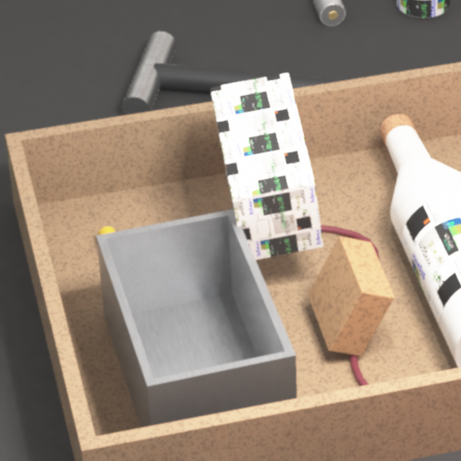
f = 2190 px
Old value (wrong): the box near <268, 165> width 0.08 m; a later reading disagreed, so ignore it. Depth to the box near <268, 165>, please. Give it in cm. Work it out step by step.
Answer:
Real size ≈ 6.6 cm
Endpoints: (227, 175), (307, 159)
Size in the image = √((307 − 227)² + (175 − 159)²) = 82 px
Depth = focal length × real size / size in the image = 2190 × 6.6 / 82 = 176.3 cm
